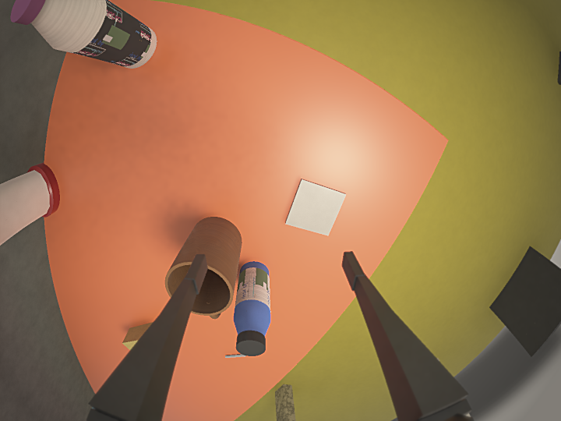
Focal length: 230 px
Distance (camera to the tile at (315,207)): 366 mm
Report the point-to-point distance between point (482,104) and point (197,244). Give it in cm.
231.5 cm.
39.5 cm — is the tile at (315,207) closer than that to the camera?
Yes.
